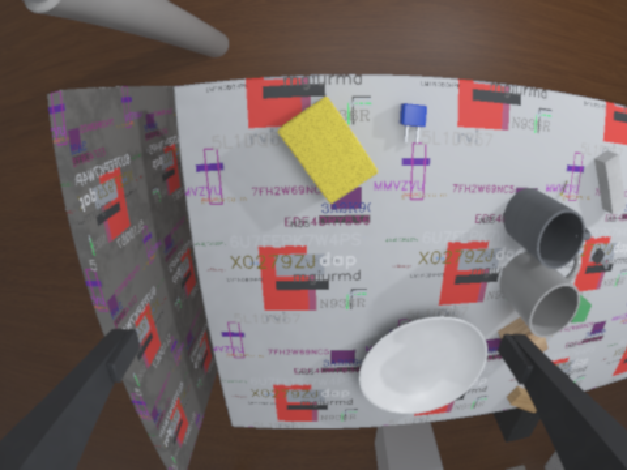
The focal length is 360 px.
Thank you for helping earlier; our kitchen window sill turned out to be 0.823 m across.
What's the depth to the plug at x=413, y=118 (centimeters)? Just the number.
35.8

